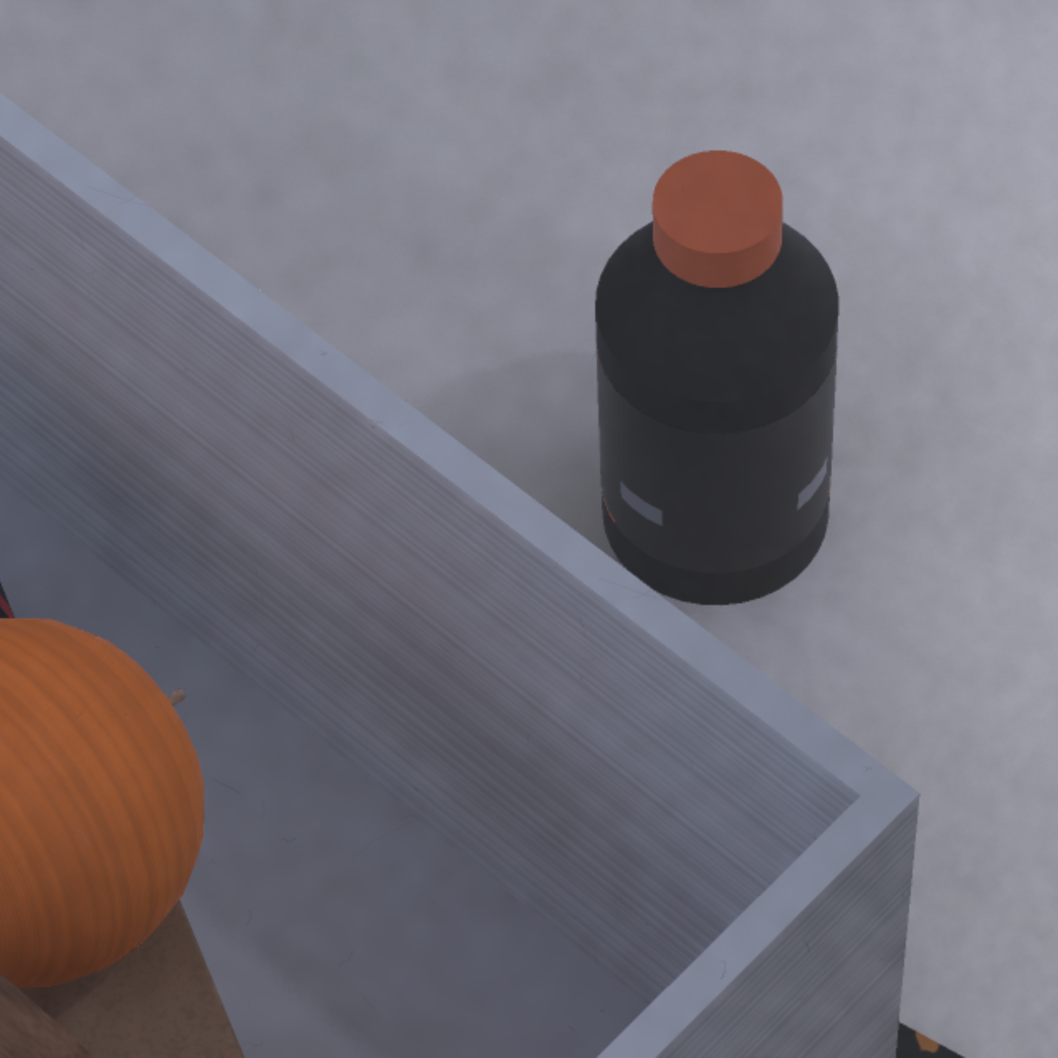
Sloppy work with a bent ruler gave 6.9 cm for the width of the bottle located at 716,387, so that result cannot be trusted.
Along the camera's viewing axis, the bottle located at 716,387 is 94.1 cm out.
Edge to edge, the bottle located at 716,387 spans 5.7 cm.
